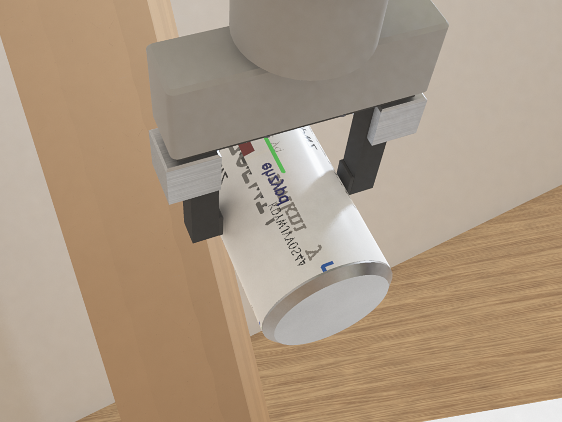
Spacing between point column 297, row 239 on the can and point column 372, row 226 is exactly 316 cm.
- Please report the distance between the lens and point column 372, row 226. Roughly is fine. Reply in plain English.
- Depth: 349 cm.
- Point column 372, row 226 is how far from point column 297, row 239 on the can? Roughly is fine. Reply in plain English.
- I'll go with the given 316 cm.
